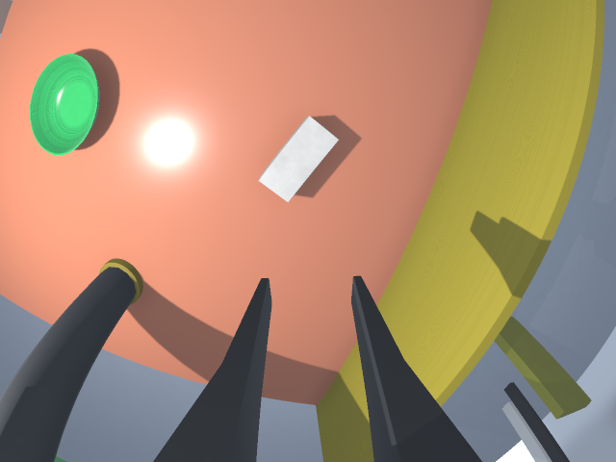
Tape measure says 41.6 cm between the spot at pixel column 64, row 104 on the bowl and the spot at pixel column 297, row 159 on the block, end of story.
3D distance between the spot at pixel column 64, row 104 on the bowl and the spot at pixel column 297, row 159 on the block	41.6 cm
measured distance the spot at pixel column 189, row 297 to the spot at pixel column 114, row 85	38.5 cm
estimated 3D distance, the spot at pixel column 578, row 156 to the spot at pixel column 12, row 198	90.1 cm
